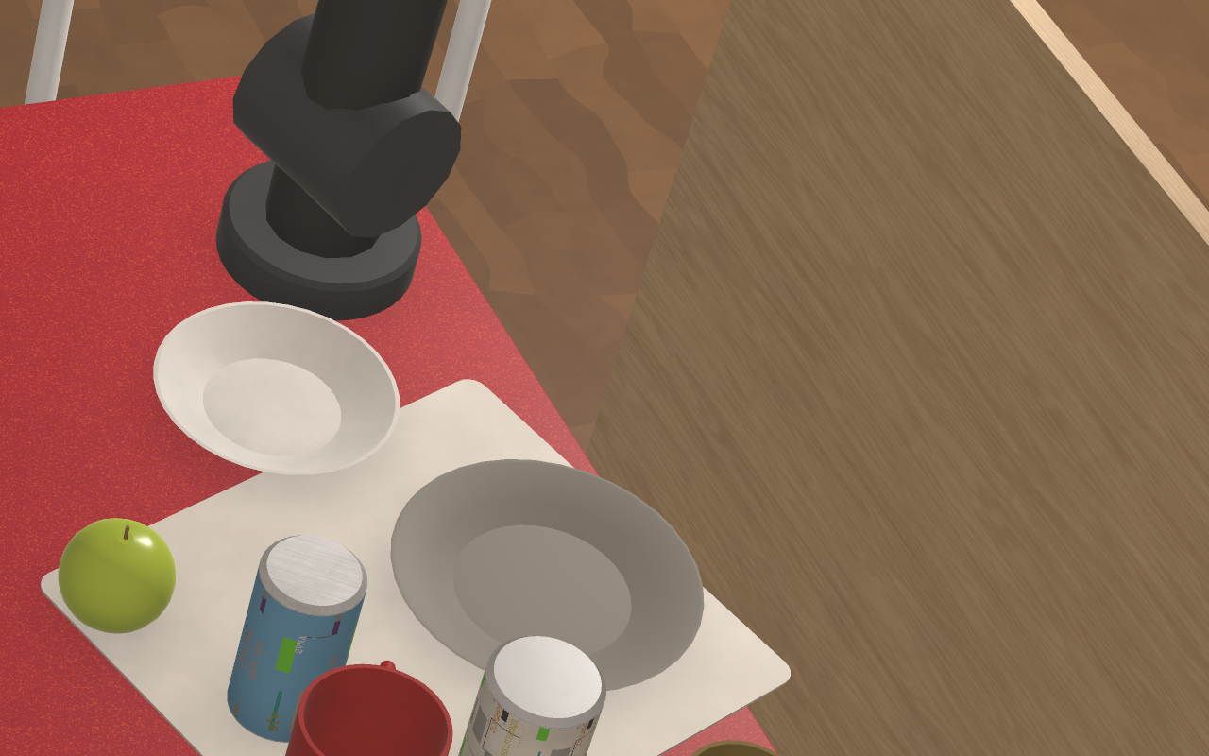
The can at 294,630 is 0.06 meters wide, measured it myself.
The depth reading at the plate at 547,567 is 2.45 meters.
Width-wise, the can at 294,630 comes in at 0.06 meters.
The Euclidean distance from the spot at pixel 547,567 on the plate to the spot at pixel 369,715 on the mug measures 0.24 meters.
